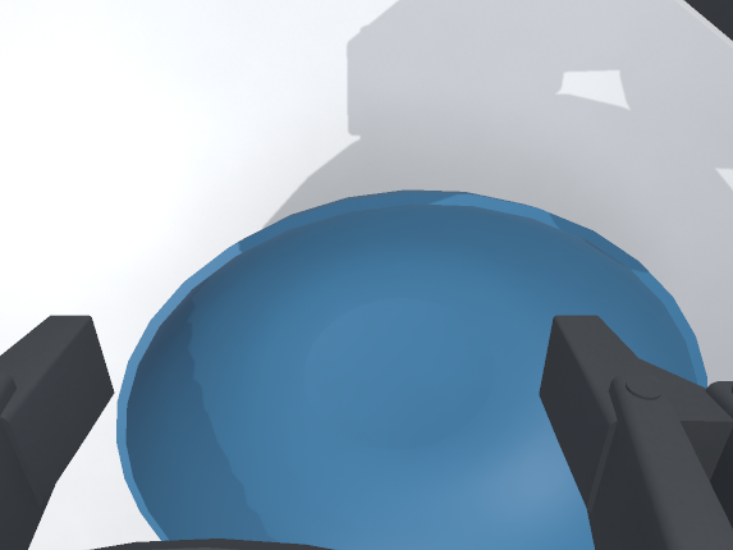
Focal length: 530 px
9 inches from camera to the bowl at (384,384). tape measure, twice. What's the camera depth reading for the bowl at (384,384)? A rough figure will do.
9 inches
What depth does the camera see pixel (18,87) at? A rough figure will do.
7 inches
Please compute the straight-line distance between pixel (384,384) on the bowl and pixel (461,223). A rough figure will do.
3 inches
